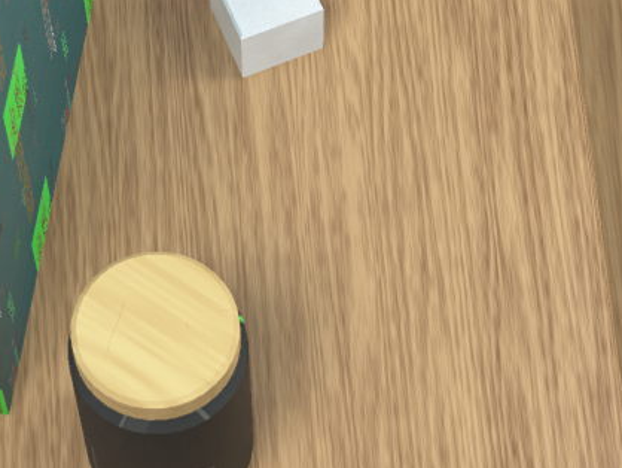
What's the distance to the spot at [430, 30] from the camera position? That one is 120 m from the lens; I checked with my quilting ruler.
That 120 m doesn't fit this picture. I'd estimate 117.4 cm.
